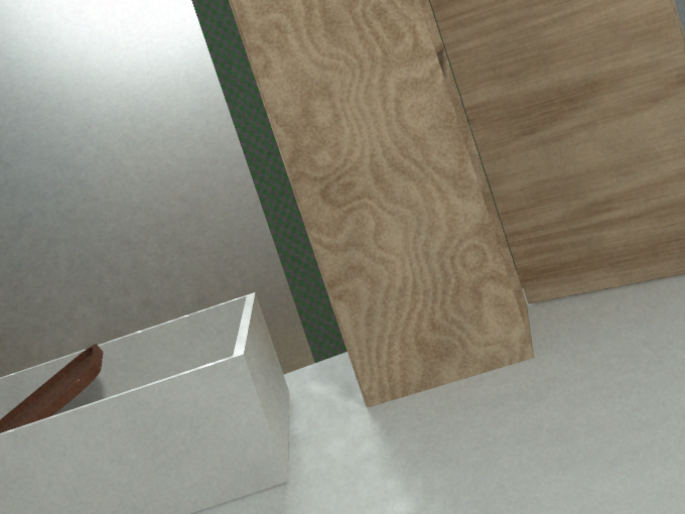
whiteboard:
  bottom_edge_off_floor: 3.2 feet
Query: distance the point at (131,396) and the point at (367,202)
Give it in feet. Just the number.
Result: 1.1
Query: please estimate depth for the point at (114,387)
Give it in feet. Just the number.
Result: 5.7
